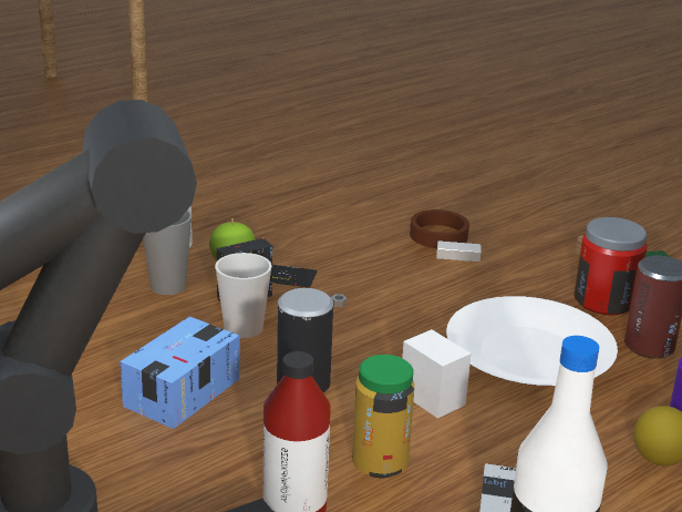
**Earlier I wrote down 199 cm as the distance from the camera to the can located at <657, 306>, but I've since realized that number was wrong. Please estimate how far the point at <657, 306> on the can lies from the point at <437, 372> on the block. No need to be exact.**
They're about 32 cm apart.

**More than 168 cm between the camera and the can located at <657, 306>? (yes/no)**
no

